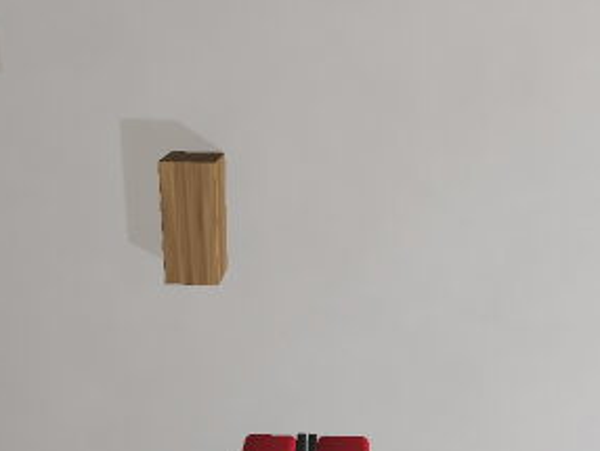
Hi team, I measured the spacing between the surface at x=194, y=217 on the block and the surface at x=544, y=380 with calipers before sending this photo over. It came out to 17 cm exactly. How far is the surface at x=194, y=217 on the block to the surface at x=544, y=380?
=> 17 cm.
